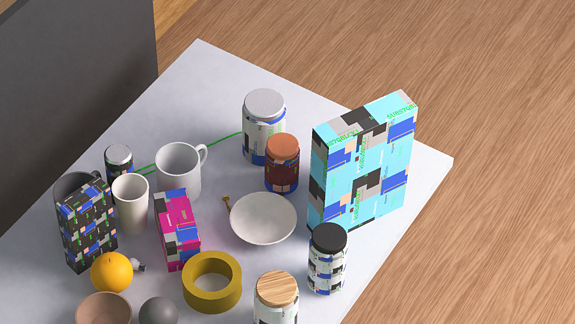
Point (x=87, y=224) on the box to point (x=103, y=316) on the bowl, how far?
Roughly 0.6 ft.
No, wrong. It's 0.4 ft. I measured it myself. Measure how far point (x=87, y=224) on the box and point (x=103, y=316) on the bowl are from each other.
0.4 ft.
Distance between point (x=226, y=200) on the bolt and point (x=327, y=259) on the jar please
Roughly 0.7 ft.
